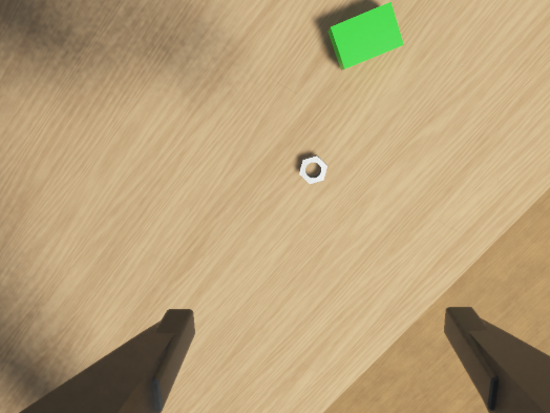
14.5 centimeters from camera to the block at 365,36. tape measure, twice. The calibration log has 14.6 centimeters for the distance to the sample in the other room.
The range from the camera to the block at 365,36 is 14.5 centimeters.
